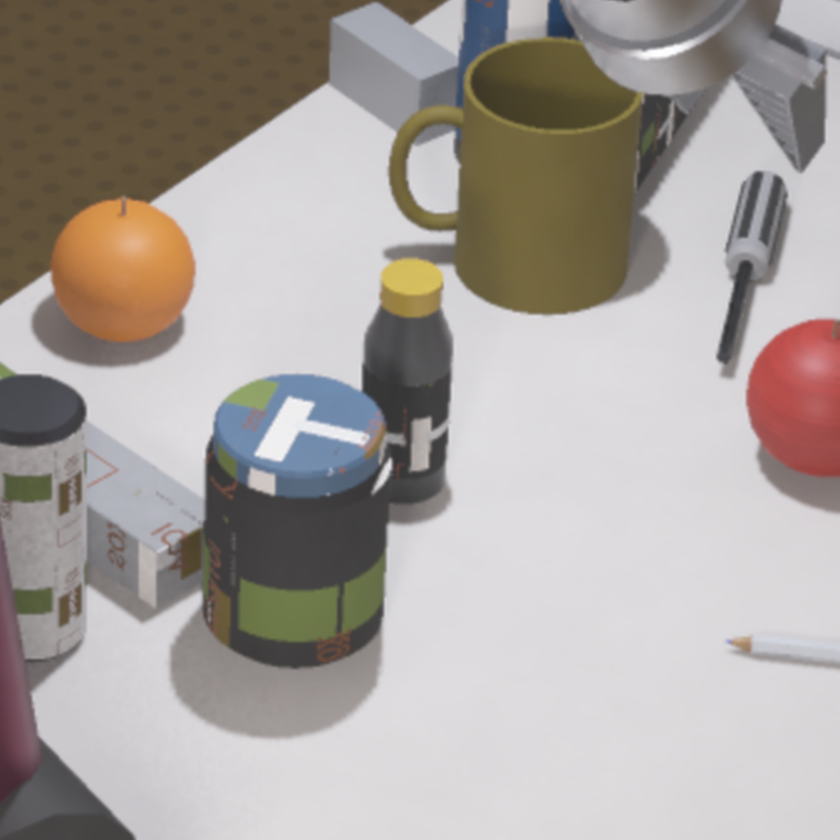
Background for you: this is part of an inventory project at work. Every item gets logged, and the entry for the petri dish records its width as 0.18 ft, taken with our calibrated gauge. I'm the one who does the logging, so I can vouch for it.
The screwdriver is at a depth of 8 ft.
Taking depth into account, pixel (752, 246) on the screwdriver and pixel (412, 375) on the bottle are 1 ft apart.
